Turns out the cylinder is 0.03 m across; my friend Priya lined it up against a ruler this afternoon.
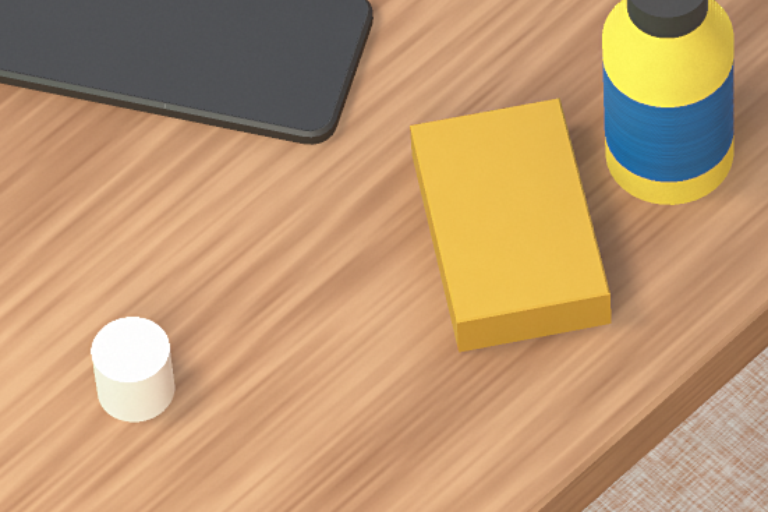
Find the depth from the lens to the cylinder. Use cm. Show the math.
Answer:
Physical span ≈ 3.0 cm (from the question)
Opposite edges: (95, 374), (170, 364)
Apparent span = sqrt((170 - 95)^2 + (374 - 364)^2) = 76 px
Focal length ≈ 6140 px
Depth = focal length * physical span / apparent span = 6140 * 3.0 / 76 = 242.4 cm
